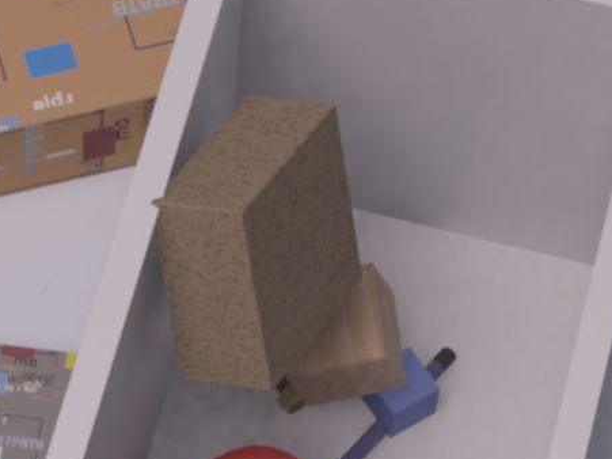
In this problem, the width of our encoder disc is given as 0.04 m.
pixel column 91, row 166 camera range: 1.83 m
